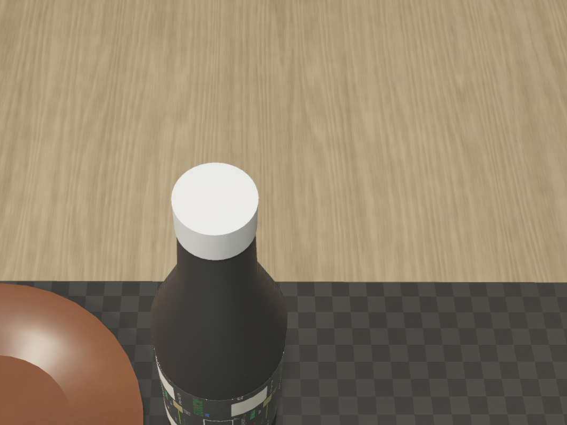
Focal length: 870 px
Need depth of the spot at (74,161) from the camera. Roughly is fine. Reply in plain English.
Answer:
The distance from the camera to the spot at (74,161) is 166 cm.
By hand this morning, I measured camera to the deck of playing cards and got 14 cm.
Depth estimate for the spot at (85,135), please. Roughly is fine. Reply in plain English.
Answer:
The spot at (85,135) has a depth from the camera of 170 cm.
